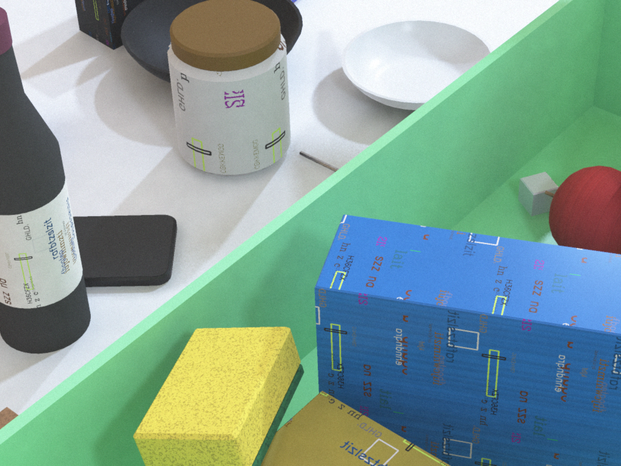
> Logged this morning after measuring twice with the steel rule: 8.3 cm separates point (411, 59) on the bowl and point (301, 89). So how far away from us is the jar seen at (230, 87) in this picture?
83.8 cm.
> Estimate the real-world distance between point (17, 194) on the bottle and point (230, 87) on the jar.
18.5 cm.
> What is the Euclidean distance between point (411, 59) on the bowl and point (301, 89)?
8.3 cm.
